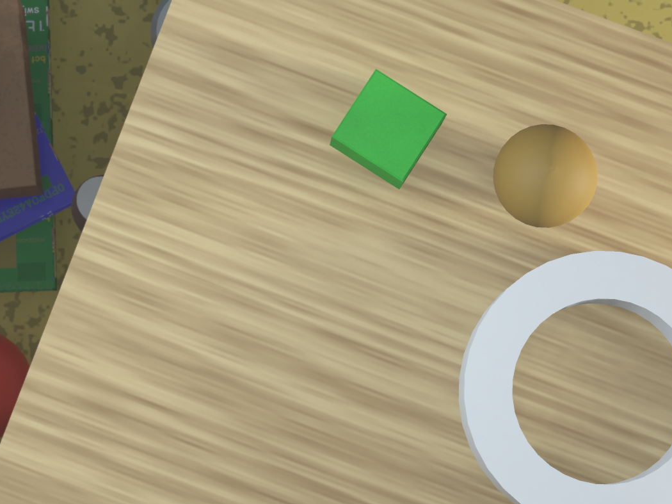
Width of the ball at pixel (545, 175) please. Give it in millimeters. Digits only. 42
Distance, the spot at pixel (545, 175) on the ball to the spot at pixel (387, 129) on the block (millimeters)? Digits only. 69
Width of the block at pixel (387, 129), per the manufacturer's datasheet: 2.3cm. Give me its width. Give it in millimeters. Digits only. 23
